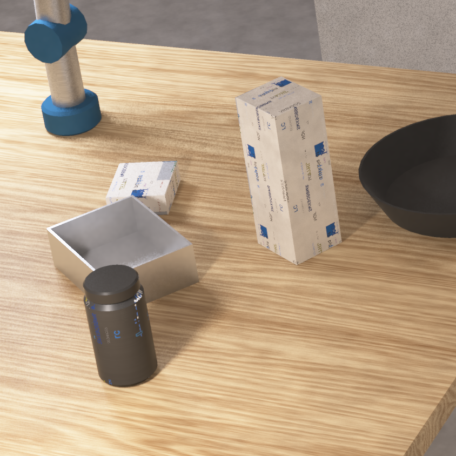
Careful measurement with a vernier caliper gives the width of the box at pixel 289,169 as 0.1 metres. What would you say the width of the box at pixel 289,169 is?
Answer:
0.1 metres, going by the figure you gave.
